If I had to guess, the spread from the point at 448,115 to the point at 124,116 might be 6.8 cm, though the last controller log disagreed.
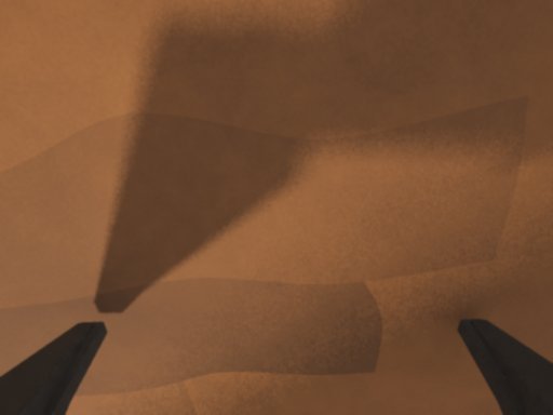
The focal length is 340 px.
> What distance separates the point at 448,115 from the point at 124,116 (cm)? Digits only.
6.4
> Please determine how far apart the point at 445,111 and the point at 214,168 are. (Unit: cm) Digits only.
4.8
